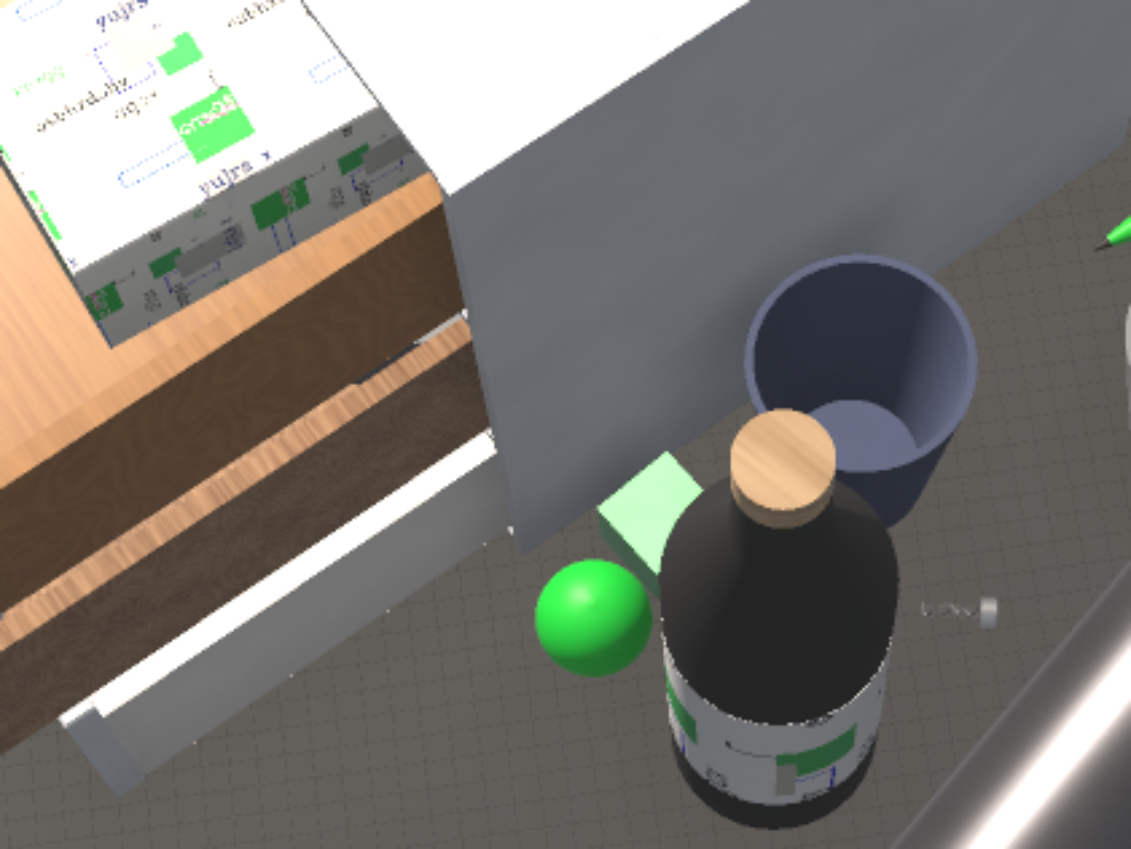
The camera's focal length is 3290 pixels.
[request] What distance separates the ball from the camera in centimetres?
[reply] 118
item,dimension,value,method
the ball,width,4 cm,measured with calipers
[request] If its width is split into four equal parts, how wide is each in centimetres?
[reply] 1
